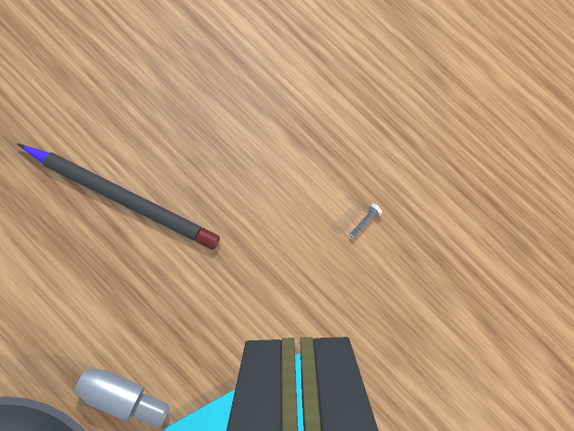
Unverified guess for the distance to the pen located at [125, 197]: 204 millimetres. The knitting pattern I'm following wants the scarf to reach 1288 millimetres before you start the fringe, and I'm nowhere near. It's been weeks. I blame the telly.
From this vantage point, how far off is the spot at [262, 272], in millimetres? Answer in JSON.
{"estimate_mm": 241}
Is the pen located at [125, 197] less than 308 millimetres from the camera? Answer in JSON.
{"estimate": true}
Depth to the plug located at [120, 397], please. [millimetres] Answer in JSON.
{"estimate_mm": 207}
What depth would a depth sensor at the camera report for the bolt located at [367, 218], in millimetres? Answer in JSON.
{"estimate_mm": 249}
